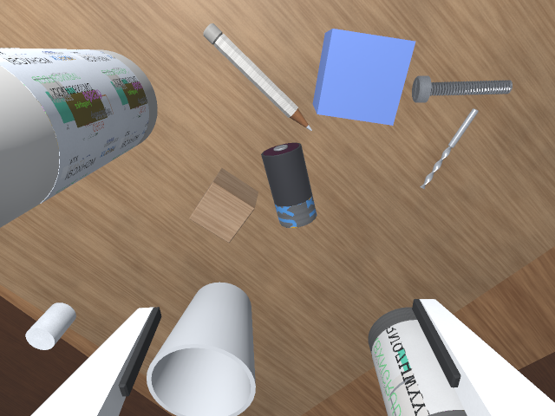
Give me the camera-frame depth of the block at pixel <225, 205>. 21.9 cm
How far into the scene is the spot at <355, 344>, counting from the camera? 30.1 cm
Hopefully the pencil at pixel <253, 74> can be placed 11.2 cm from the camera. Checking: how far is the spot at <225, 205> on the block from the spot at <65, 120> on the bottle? 10.3 cm
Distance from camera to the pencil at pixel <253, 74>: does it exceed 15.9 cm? yes
